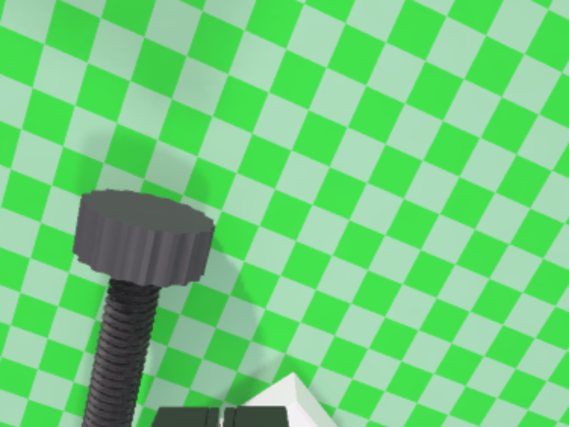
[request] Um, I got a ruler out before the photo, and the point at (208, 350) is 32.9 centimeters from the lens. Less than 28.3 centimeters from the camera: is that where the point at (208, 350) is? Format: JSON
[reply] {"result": false}
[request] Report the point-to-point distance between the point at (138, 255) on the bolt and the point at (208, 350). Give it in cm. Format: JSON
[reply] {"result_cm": 10.6}
